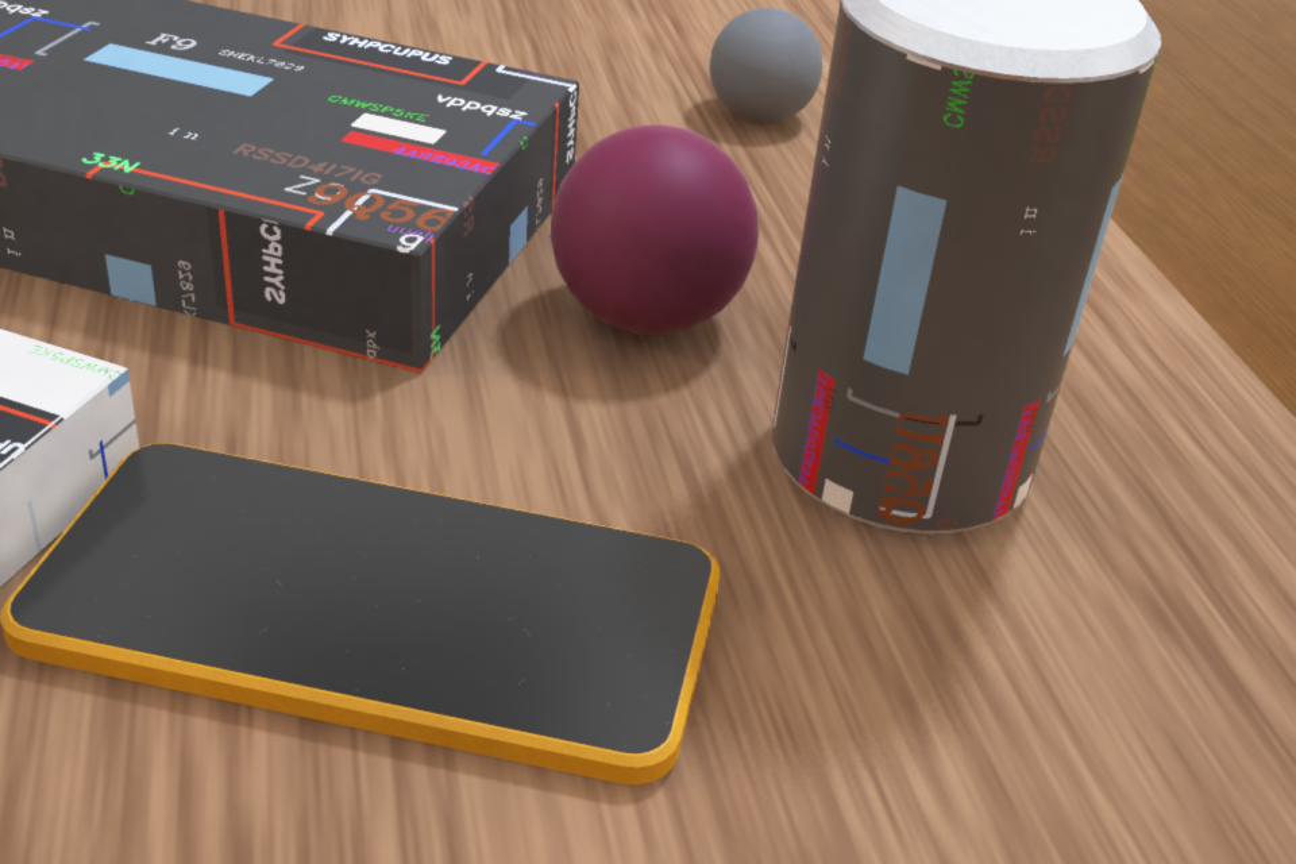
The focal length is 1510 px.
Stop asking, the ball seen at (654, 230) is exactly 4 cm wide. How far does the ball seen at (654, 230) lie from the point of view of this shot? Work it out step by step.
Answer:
Real span ~ 4.0 cm (as stated)
Opposite edges: (551, 229), (758, 229)
Span in the image = 758 - 551 = 207 px
Depth = focal length * real span / span in the image = 1510 * 4.0 / 207 = 29.2 cm
